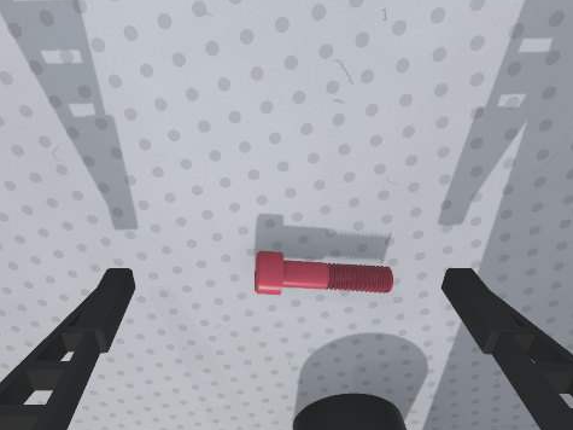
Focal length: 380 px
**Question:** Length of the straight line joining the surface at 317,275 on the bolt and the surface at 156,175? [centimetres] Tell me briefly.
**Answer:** Approximately 6.5 centimetres.

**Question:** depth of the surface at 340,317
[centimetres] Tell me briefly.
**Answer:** Roughly 16.1 centimetres.

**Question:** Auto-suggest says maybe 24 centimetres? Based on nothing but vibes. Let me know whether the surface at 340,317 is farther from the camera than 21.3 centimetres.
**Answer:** no

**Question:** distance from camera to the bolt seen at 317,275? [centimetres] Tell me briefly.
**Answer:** 13.4 centimetres from the camera.

